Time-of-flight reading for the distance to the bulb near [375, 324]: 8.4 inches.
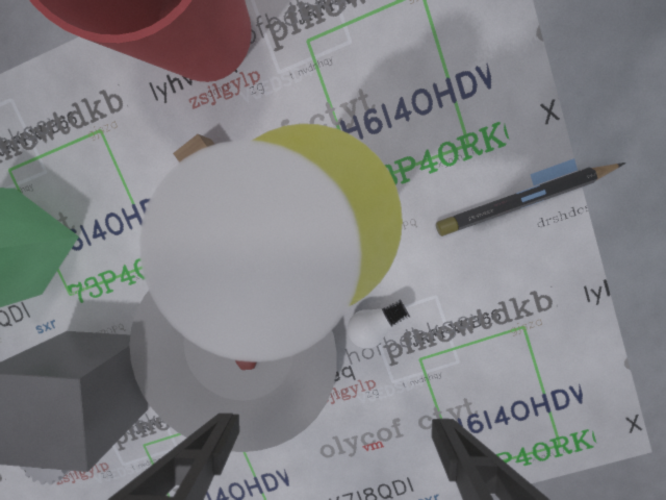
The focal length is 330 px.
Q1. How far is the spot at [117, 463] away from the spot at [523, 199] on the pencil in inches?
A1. Straight line: 14.1 inches.

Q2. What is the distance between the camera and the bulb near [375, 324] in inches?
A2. The stated value is 8.4 inches.

